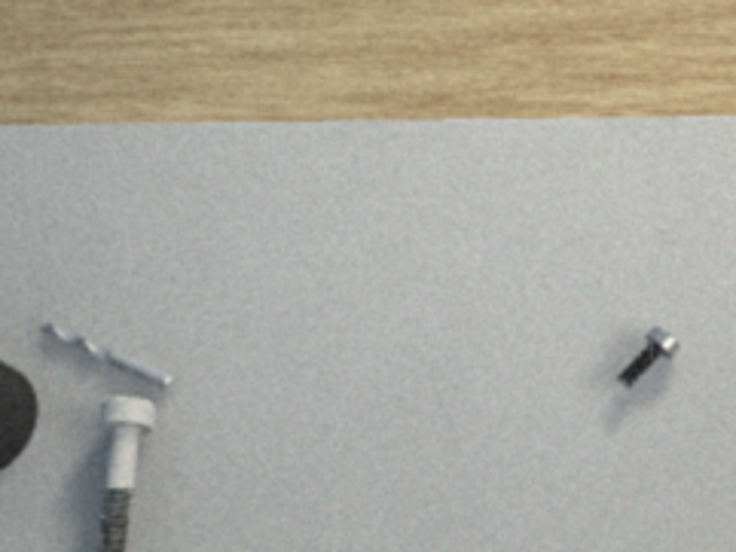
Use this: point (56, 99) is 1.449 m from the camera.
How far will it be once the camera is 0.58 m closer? 0.869 m
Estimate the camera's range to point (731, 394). 0.345 m
